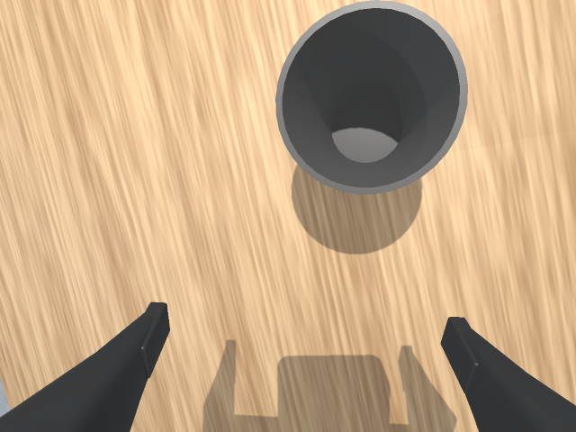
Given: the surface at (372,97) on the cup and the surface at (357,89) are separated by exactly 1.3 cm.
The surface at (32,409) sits 8 cm from the camera.
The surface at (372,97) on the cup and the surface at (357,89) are 1.3 cm apart.
